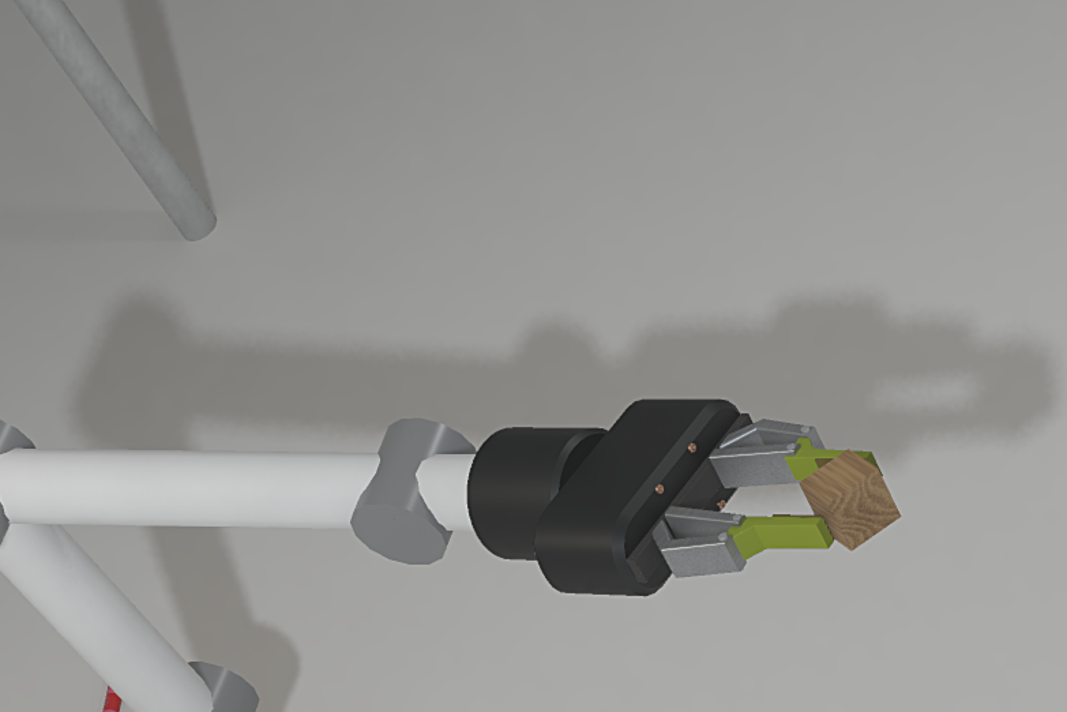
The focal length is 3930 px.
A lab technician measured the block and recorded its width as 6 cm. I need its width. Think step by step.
Actual span = 6.0 cm (given)
So the width is 6.0 cm.
